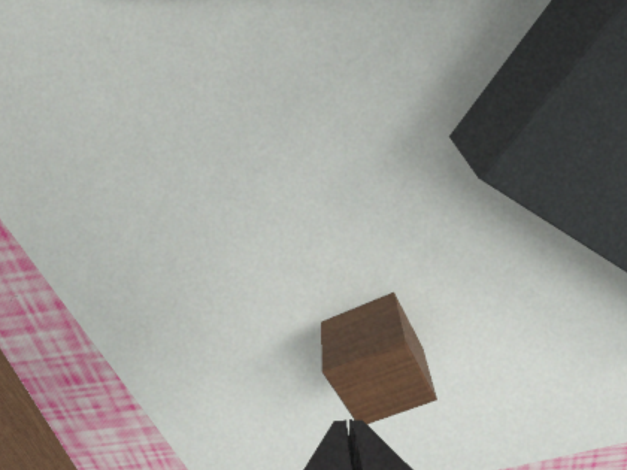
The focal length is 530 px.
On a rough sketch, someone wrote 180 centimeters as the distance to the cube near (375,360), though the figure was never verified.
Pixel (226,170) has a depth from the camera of 21 centimeters.
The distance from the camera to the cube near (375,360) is 21 centimeters.
